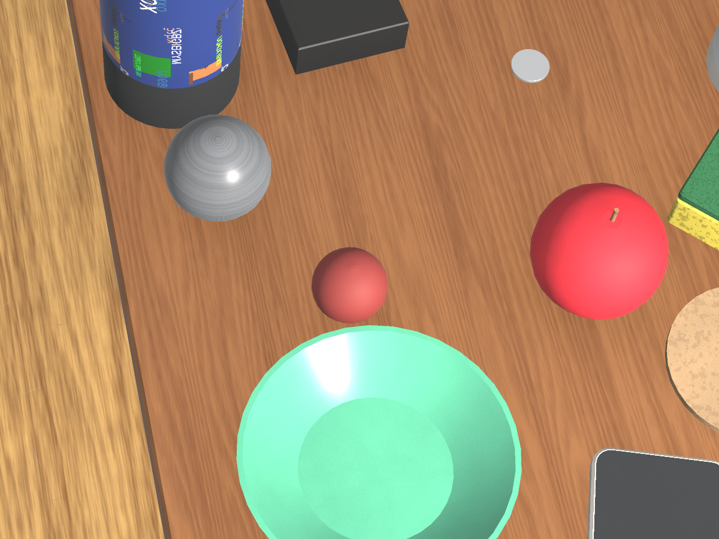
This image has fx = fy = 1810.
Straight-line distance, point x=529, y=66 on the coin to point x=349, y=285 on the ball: 20 cm.
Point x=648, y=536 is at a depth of 90.3 cm.
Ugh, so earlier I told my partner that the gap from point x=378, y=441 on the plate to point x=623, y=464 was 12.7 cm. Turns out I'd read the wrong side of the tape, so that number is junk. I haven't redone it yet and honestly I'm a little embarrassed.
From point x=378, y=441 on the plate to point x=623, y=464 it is 12.5 cm.
